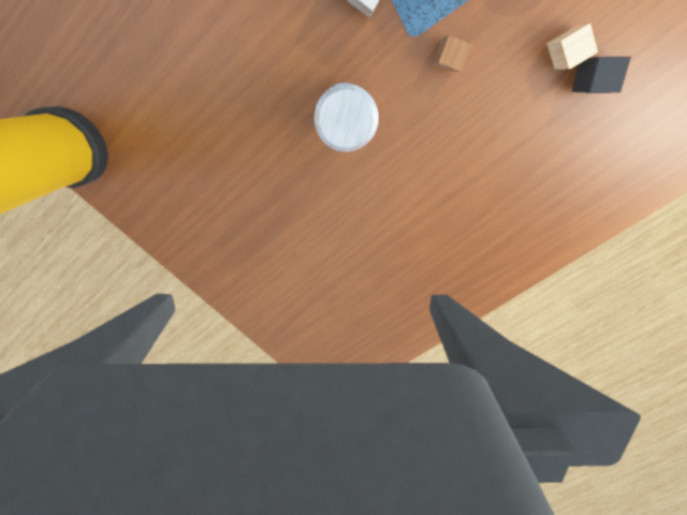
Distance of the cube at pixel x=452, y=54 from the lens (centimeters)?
Somewhere near 37.6 cm.
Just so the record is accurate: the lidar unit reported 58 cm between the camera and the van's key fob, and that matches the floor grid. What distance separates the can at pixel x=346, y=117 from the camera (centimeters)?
30.1 cm from the camera.
